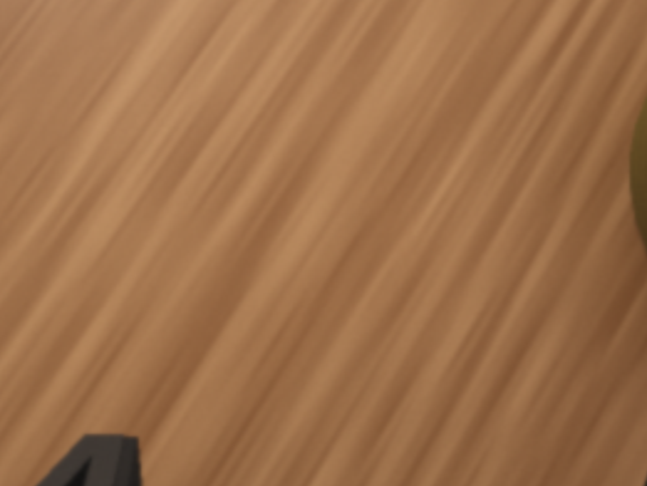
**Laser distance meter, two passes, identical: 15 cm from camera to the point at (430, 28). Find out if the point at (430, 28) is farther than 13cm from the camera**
Yes.

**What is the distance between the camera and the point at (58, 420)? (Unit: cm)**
The depth is 13.3cm.

